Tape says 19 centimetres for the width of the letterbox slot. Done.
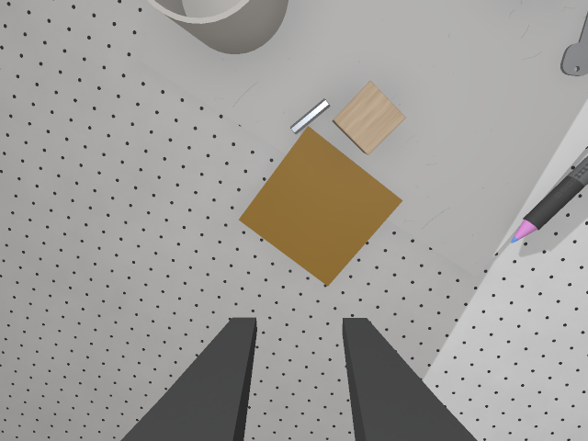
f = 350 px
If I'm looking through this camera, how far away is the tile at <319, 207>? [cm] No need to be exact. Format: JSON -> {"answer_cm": 31}
